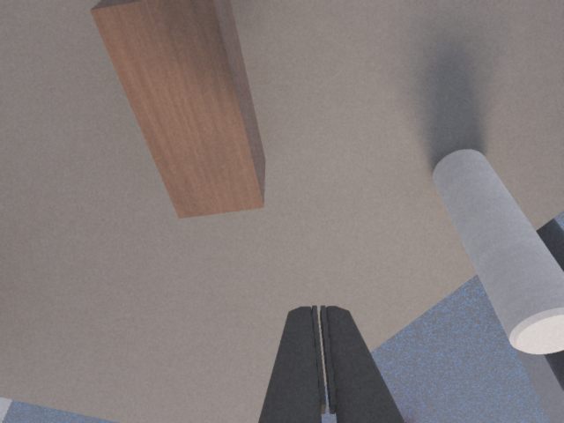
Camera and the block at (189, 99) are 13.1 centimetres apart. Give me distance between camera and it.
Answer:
13.1 centimetres.
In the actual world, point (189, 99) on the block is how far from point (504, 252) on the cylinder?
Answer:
Approx. 11.3 centimetres.
